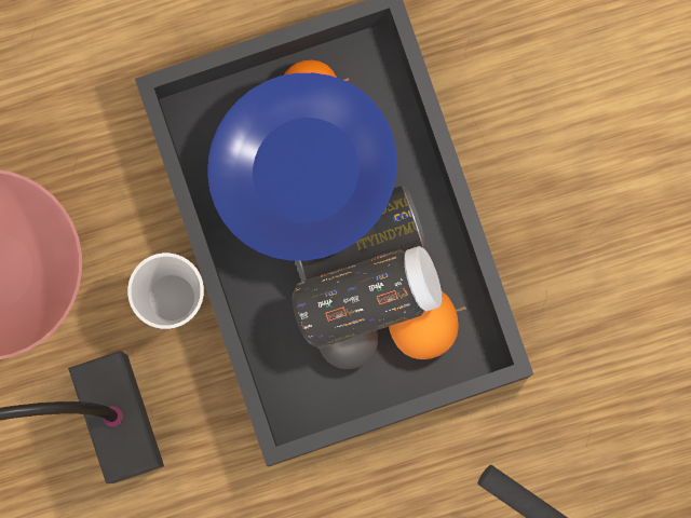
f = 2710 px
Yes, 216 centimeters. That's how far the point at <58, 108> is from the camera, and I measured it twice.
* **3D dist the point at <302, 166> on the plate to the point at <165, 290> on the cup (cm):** 15
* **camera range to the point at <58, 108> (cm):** 216
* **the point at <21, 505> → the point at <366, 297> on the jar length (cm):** 33
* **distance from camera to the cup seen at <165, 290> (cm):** 214
